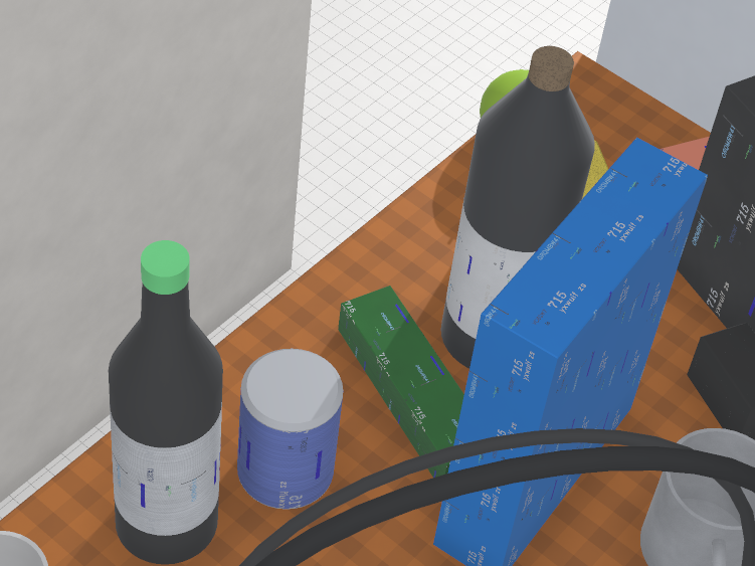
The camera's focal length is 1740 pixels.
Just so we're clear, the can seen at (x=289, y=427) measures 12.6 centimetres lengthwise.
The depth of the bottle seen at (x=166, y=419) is 114.2 centimetres.
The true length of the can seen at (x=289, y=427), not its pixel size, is 12.6 centimetres.
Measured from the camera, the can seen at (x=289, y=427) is 123.8 centimetres away.
